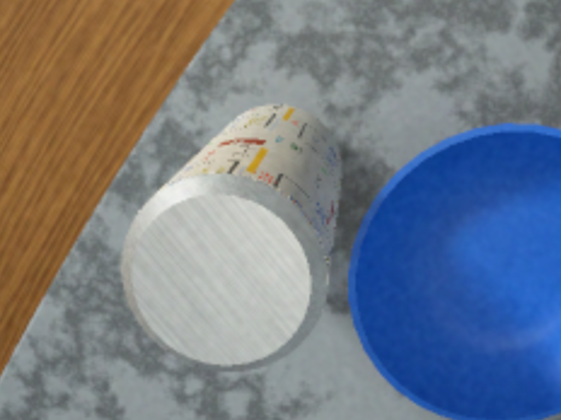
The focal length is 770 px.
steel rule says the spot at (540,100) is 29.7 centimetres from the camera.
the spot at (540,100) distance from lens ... 29.7 centimetres.
